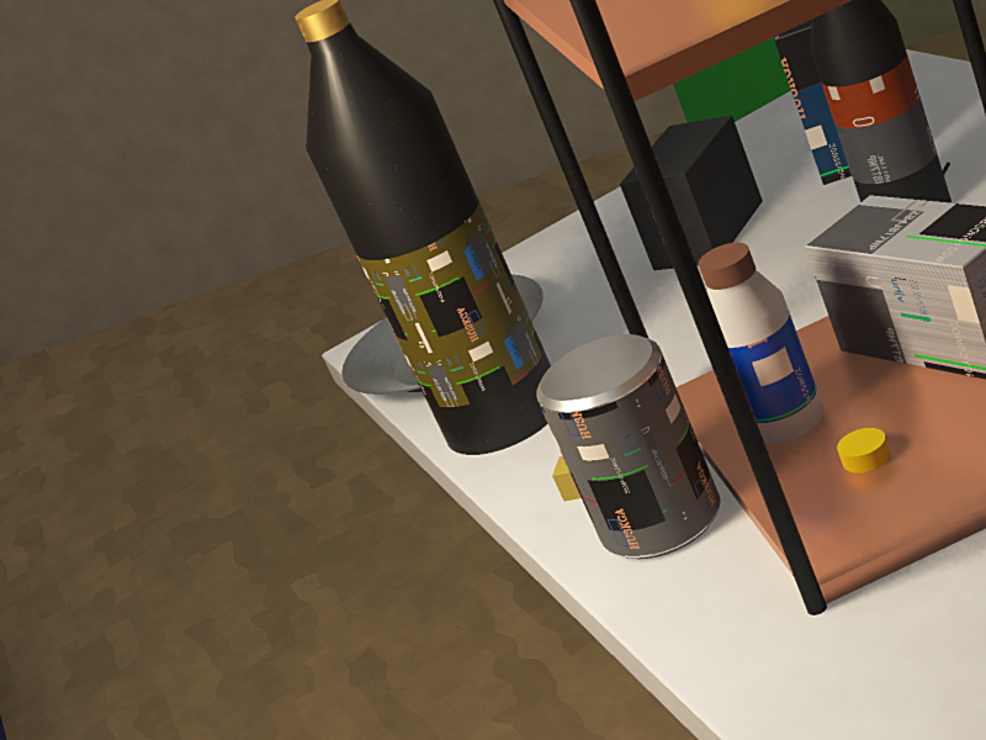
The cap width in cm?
2.6
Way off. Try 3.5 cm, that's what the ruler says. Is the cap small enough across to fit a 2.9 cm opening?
no
